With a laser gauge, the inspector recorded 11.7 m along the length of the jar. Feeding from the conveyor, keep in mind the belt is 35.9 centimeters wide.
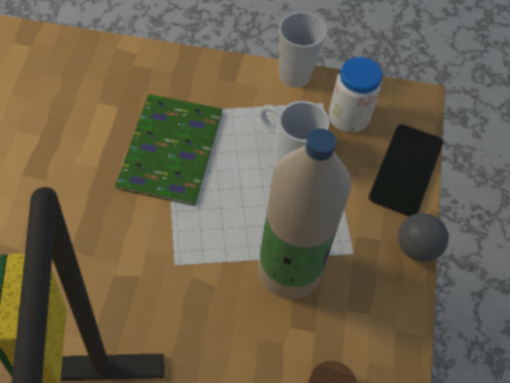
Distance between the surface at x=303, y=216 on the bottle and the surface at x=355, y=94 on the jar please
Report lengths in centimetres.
~32.7 centimeters.
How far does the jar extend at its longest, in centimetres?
That 11.7 m doesn't fit this picture. I'd estimate 11.7 centimeters.
